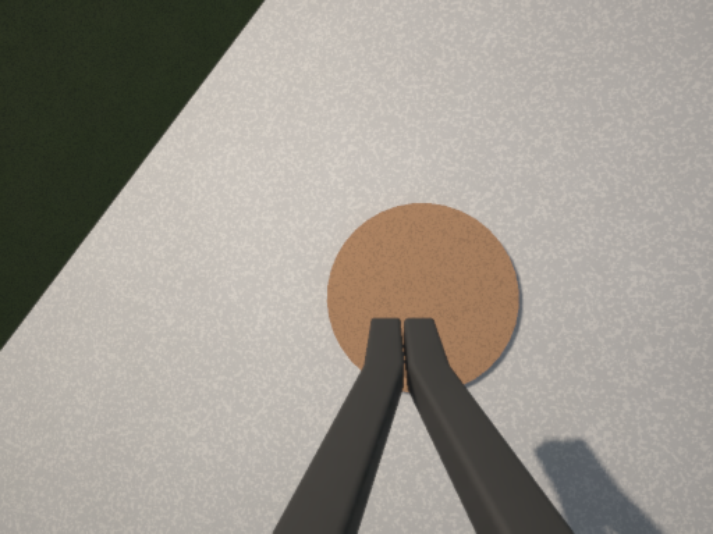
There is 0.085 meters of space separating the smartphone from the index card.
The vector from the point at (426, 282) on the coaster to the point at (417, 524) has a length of 0.123 meters.
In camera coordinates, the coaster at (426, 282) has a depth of 0.235 meters.
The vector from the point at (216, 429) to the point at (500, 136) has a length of 0.227 meters.
